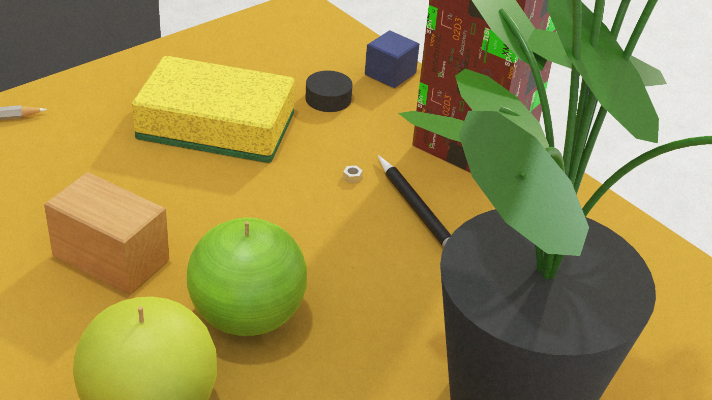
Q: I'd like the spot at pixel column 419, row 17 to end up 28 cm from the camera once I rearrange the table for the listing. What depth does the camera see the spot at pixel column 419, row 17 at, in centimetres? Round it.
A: About 234 cm from the camera.
